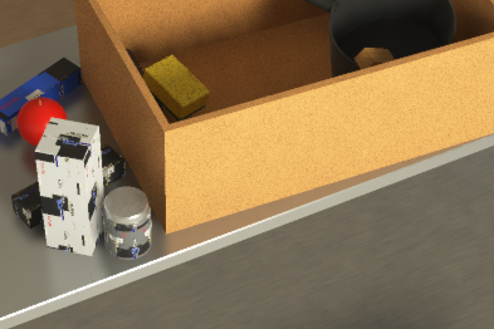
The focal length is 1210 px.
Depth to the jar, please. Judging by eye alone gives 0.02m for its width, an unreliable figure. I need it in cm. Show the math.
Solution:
Physical span ≈ 6.9 cm
Opposite edges: (103, 224), (149, 221)
Apparent span = √((149 − 103)² + (224 − 221)²) = 46 px
Distance from the camera = focal length × physical span / apparent span = 1210 × 6.9 / 46 = 181.5 cm
